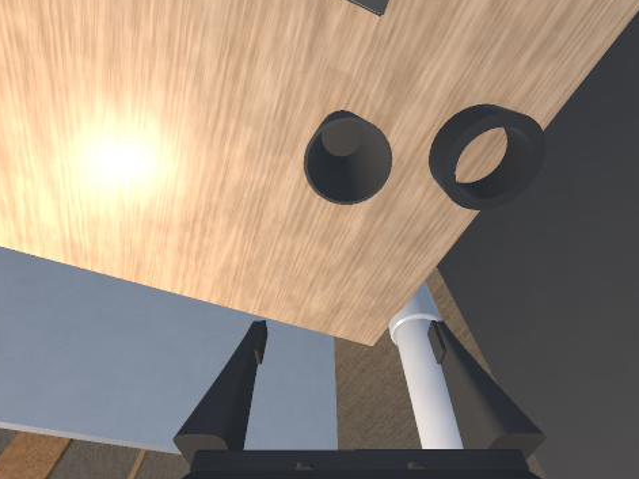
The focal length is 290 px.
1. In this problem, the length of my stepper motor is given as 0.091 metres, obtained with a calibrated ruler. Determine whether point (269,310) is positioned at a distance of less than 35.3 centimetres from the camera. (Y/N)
N
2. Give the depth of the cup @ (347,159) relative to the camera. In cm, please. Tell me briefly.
32.9 centimetres, roughly.
